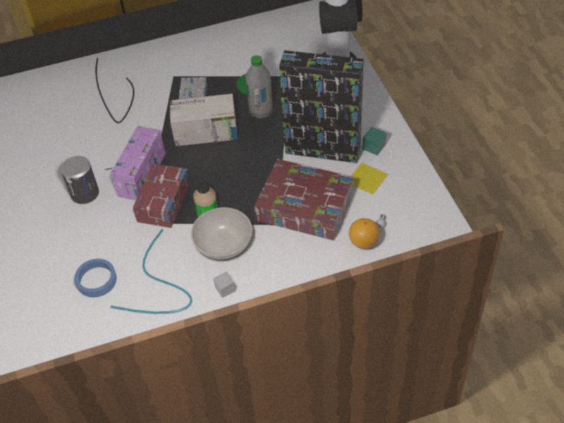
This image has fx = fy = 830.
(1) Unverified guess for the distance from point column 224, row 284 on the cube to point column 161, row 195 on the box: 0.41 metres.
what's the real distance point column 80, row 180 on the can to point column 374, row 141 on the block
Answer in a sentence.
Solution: That's roughly 0.75 metres.
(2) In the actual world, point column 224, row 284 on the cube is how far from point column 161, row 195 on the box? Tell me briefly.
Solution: About 0.3 metres, straight-line.
